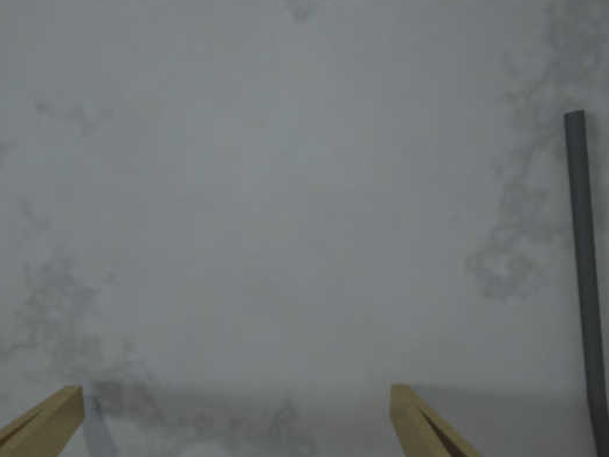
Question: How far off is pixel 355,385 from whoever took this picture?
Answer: roughly 86 mm

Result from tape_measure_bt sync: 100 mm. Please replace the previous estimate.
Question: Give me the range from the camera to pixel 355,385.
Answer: 100 mm

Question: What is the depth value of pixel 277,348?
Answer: roughly 98 mm

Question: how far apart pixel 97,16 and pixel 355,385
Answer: roughly 115 mm

